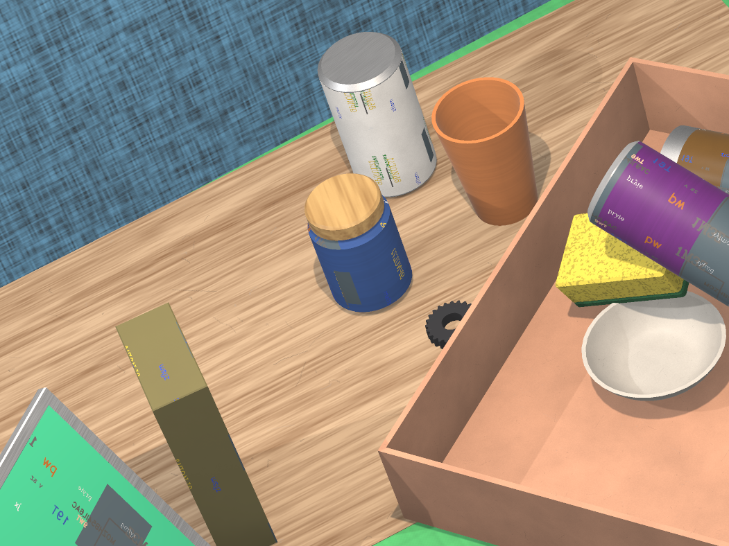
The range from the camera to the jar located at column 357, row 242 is 2.01 metres.
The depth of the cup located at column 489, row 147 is 2.02 metres.
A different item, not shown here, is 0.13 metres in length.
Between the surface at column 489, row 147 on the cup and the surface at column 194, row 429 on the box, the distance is 0.34 metres.
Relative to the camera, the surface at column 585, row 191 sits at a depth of 2.05 metres.
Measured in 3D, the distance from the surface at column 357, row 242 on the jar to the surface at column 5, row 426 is 0.31 metres.
